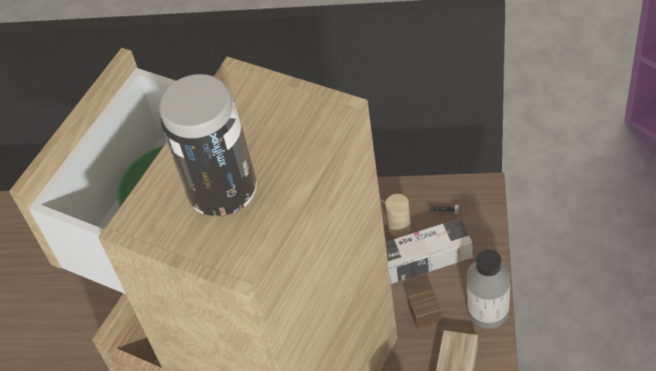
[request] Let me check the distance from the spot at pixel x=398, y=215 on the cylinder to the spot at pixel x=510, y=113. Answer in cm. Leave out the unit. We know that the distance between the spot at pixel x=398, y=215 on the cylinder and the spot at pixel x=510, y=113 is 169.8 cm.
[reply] 169.8
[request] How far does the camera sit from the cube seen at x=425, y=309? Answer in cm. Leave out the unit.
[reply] 189.1
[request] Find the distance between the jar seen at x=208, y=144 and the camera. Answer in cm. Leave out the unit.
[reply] 123.8
